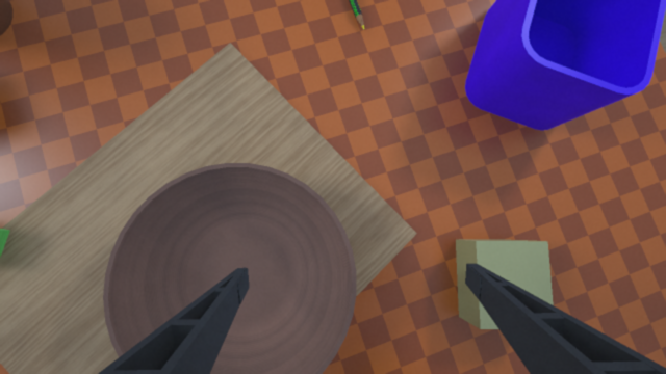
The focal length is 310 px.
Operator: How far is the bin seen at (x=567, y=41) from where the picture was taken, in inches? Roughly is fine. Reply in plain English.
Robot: 11 inches from the camera.
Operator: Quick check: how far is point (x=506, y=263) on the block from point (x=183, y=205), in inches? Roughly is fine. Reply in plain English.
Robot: 9 inches or so.
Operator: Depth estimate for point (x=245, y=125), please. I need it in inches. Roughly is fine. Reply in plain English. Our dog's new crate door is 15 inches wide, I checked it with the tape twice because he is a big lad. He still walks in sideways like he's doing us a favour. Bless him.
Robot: Roughly 10 inches from the viewpoint.
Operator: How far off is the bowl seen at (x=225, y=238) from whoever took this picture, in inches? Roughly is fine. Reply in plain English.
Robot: I'd say 9 inches.
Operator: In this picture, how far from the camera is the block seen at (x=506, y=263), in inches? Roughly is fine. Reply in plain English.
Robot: Looks like 9 inches.
